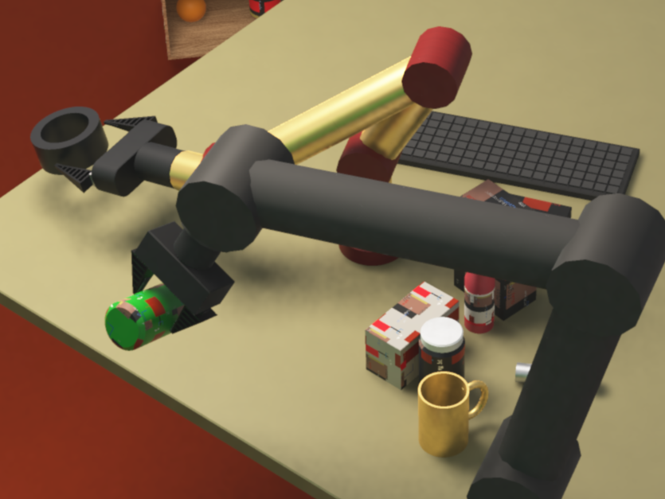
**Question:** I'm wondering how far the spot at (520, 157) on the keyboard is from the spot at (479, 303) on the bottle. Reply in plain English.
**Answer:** Measured point to point, the spot at (479, 303) on the bottle and the spot at (520, 157) on the keyboard are 1.2 ft apart.

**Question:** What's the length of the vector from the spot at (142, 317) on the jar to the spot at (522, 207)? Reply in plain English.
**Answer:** A straight line from the spot at (142, 317) on the jar to the spot at (522, 207) would be 2 ft long.

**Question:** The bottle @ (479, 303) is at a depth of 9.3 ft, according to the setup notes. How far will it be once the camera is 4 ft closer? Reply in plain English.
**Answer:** That comes to 5.3 ft.

